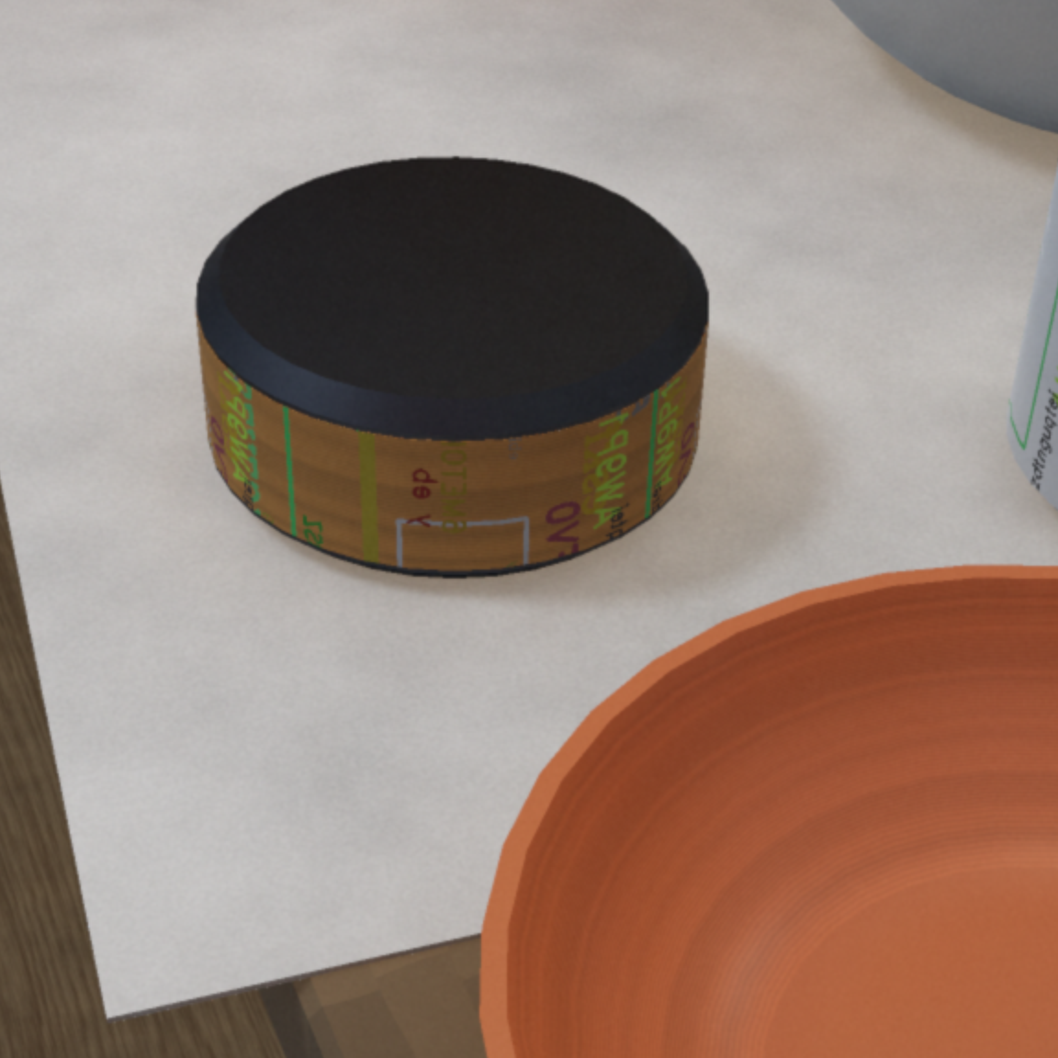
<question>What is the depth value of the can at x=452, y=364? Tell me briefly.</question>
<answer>Close to 317 mm.</answer>
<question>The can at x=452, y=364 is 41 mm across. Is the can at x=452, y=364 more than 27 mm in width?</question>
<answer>yep</answer>
